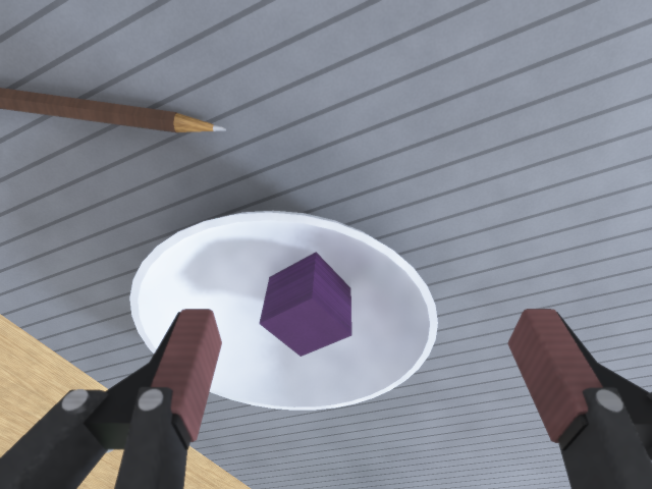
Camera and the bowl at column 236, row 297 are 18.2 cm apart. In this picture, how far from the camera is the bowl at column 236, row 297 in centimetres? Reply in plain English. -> 18.2 cm, going by the figure you gave.
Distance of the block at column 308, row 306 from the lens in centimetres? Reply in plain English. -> That's 14.4 cm.
